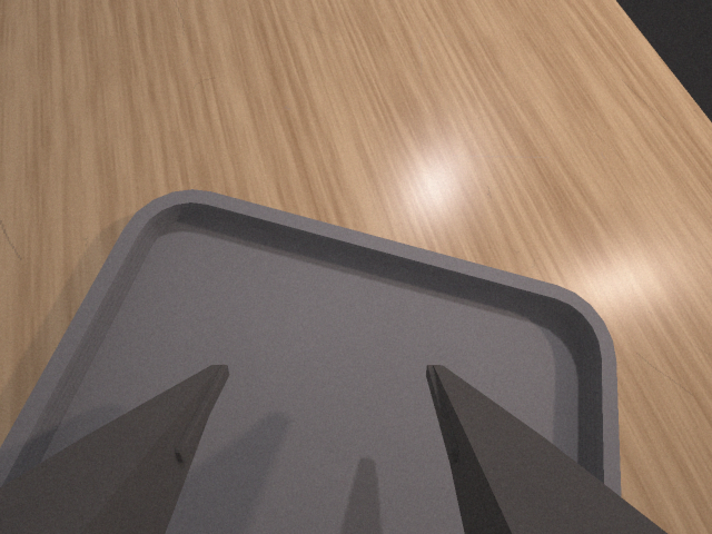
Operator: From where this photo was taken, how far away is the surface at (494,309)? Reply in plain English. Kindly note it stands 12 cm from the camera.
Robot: Along the camera's viewing axis, the surface at (494,309) is 12 cm out.
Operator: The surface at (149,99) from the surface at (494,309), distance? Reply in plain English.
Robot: The segment joining the surface at (149,99) and the surface at (494,309) has a length of 17 cm.
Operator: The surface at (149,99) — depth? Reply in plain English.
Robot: The depth of the surface at (149,99) is 14 cm.
